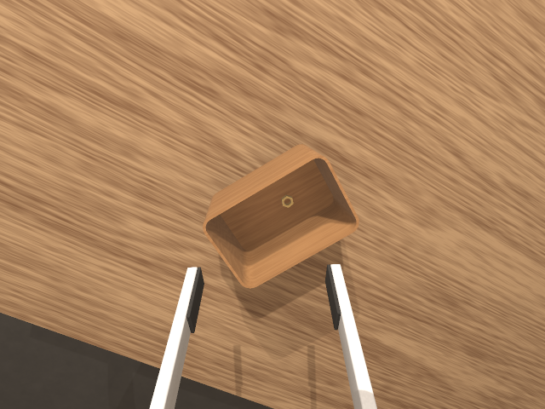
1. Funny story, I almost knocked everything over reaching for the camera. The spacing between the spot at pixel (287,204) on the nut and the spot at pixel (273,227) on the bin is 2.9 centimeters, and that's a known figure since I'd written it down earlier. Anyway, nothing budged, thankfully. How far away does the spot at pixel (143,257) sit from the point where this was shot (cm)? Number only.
33.1
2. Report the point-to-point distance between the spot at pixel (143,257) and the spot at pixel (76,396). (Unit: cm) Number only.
155.6
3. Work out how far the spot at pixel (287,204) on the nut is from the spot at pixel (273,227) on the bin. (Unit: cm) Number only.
2.9
